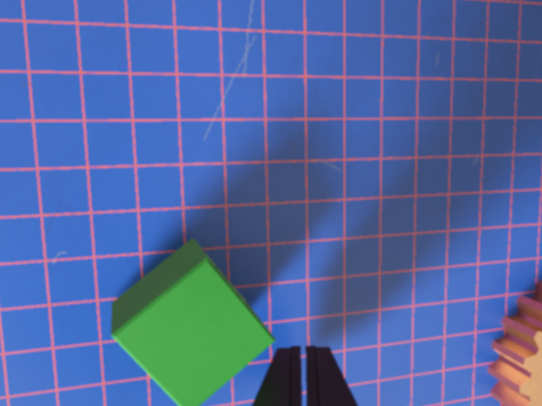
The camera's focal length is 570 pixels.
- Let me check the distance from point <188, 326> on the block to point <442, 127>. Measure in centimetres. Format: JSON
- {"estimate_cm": 8.1}
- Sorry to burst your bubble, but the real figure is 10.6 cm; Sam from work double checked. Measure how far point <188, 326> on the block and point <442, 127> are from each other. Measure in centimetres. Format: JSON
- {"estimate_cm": 10.6}
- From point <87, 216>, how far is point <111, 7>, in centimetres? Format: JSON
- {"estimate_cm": 5.7}
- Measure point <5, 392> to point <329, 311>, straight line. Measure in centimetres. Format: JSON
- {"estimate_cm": 9.8}
